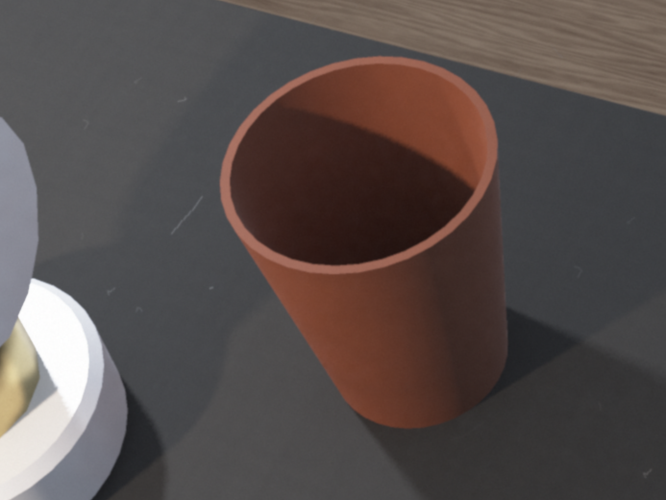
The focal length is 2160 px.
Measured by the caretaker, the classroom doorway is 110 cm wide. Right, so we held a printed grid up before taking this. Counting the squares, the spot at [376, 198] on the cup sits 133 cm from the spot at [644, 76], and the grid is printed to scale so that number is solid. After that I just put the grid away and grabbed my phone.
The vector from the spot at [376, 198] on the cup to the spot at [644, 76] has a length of 133 cm.
